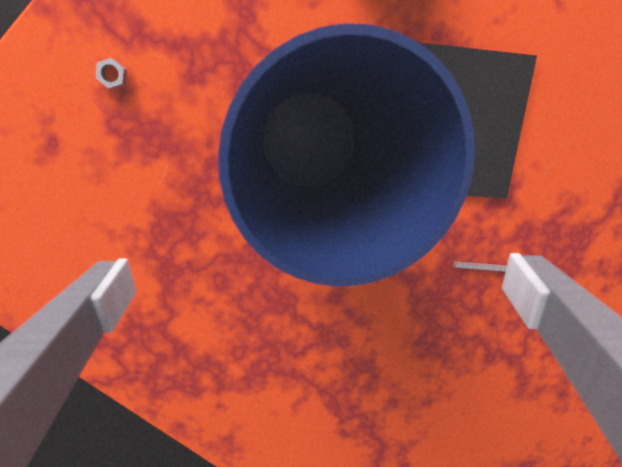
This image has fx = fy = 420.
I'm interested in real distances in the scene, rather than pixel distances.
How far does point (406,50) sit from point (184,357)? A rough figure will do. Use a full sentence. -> A string stretched from point (184,357) to point (406,50) would measure 9 inches.
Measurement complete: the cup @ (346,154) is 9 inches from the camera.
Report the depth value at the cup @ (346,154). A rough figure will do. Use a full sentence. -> The depth at the cup @ (346,154) is 9 inches.
